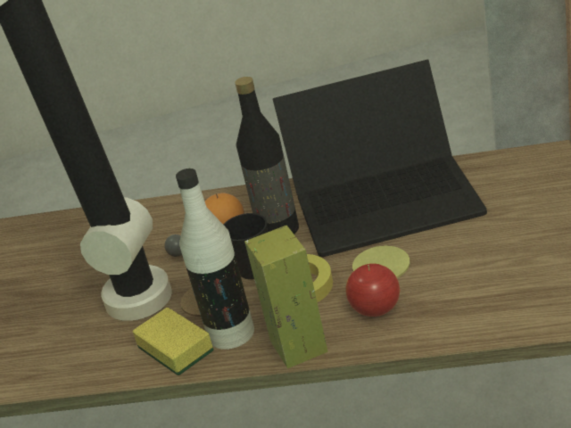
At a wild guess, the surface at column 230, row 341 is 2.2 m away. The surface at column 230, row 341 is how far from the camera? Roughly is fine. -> about 1.6 m
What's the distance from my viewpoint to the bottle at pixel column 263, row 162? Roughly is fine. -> about 1.7 m
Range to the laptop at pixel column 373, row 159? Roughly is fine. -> about 1.9 m
